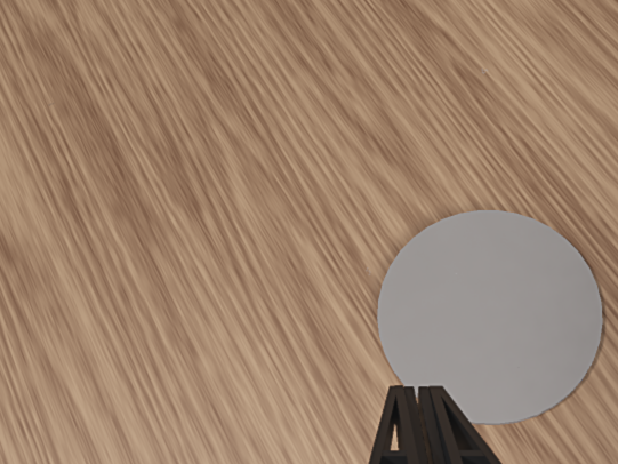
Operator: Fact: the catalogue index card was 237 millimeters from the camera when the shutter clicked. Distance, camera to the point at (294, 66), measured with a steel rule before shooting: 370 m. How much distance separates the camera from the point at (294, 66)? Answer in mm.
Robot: About 370 millimeters, going by the photo. Is 370 m a typo?
